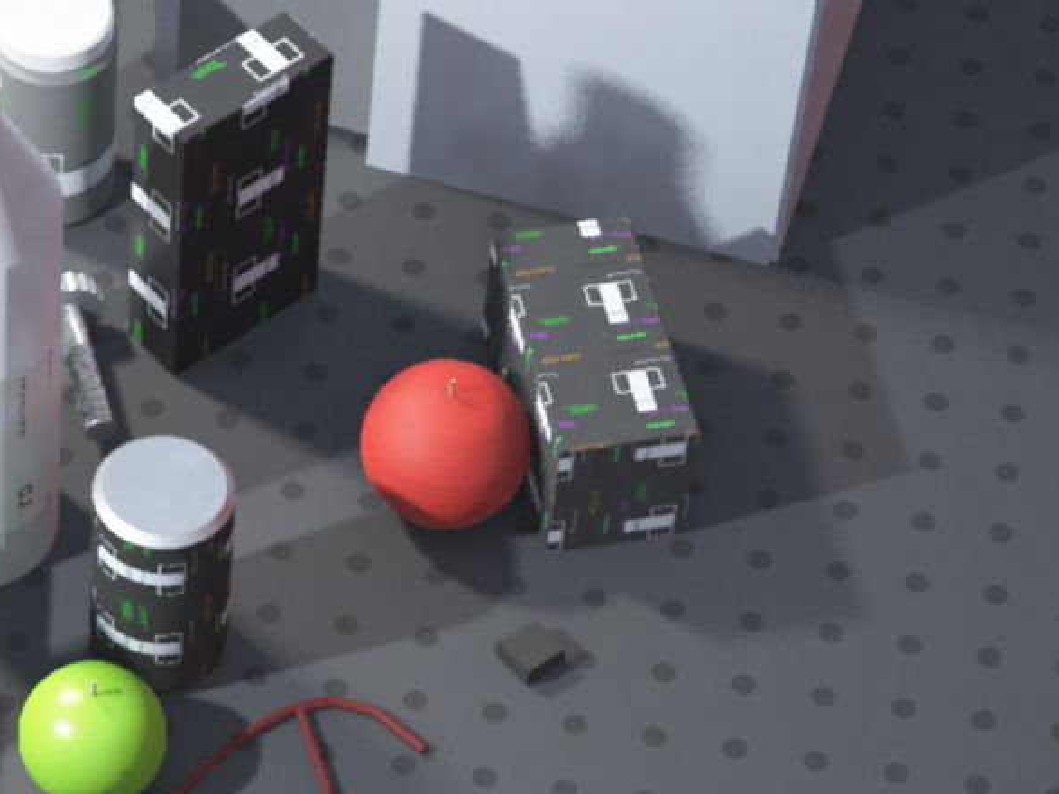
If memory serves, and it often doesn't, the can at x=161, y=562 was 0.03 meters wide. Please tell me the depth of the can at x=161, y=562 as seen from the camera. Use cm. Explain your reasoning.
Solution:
Physical span ≈ 6.4 cm
Edge pixels: (90, 562), (229, 566)
Span in pixels = sqrt((229 - 90)^2 + (566 - 562)^2) = 139 px
Focal length ≈ 5330 px
Depth = focal length * physical span / span in pixels = 5330 * 6.4 / 139 = 245.4 cm
